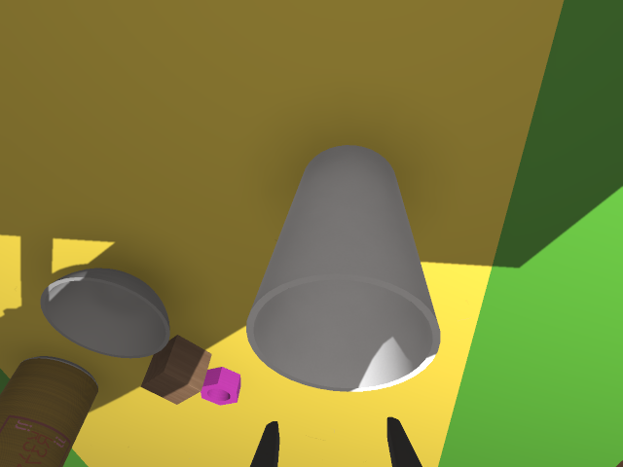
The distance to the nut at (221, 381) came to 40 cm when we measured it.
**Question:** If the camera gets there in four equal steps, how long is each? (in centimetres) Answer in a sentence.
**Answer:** Going by the figure you gave, it's 10 centimeters.

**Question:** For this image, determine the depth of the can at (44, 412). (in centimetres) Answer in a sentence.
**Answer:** The depth is 38.7 centimeters.

